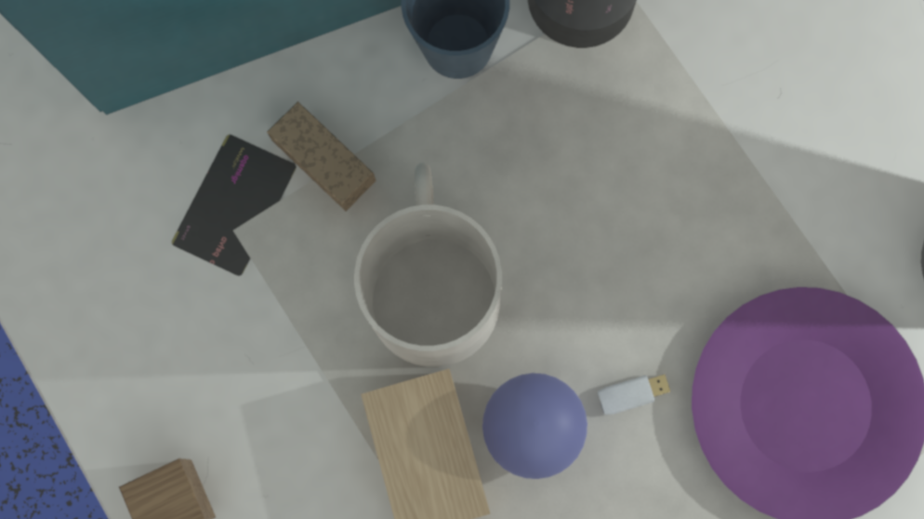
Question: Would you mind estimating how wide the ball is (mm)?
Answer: 65

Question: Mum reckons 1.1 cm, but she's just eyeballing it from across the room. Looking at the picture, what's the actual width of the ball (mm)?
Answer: 65

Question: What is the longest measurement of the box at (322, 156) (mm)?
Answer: 76

